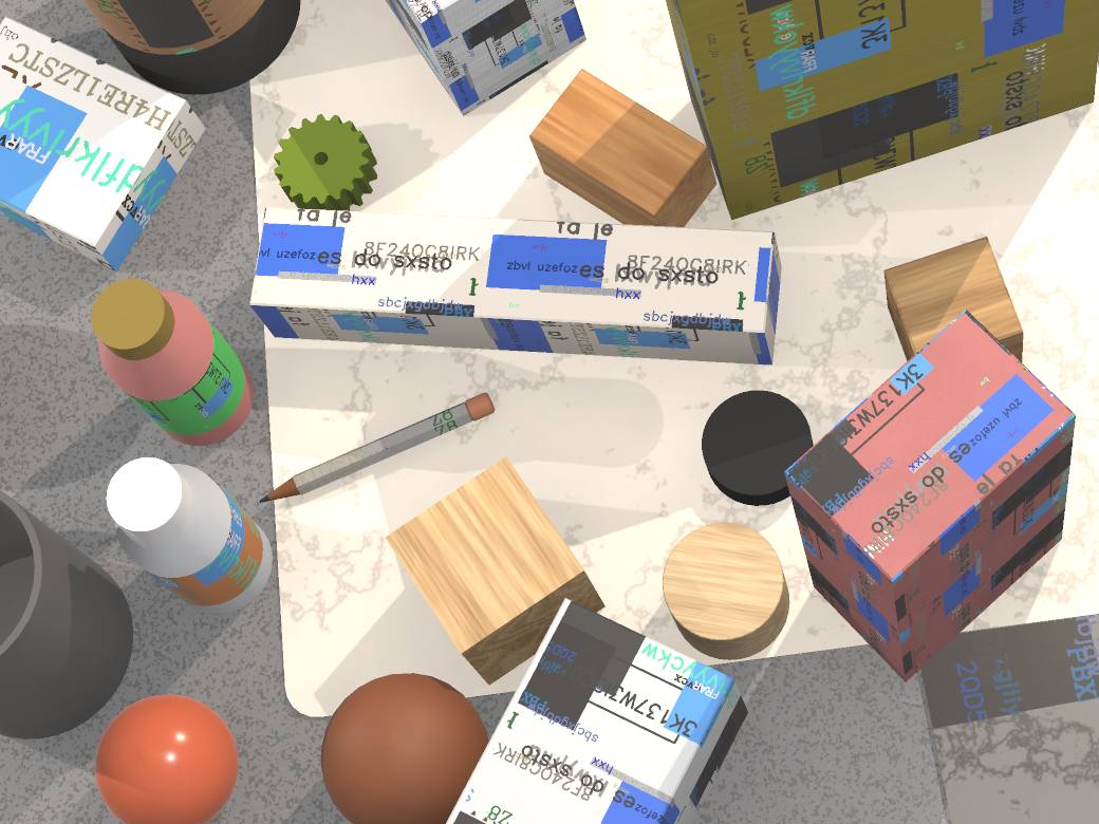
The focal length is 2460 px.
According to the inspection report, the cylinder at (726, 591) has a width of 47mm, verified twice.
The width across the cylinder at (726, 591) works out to 47mm.
